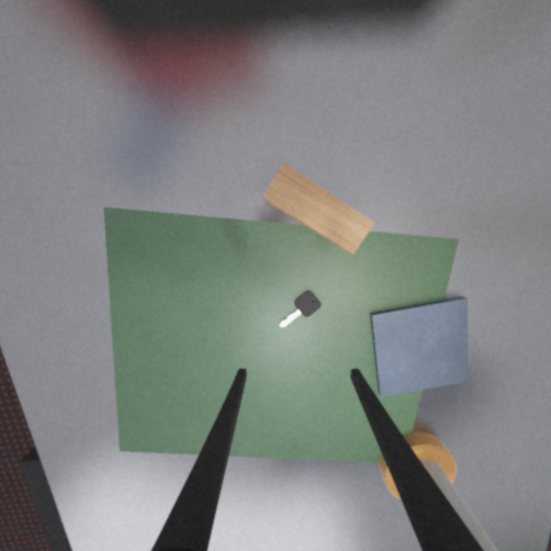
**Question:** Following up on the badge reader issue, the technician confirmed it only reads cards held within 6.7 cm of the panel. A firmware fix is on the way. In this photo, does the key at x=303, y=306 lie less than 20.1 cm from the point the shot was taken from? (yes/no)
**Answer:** no

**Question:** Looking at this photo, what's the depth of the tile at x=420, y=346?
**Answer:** Roughly 26.9 cm from the viewpoint.

